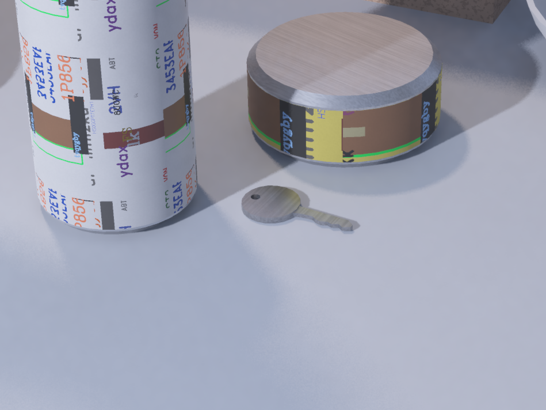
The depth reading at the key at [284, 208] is 681 mm.
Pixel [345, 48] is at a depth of 727 mm.
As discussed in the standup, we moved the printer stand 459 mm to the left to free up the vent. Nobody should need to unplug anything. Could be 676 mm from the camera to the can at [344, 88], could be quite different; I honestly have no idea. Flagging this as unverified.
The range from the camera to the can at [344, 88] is 697 mm.
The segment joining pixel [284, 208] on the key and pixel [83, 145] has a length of 89 mm.
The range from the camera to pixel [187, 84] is 659 mm.
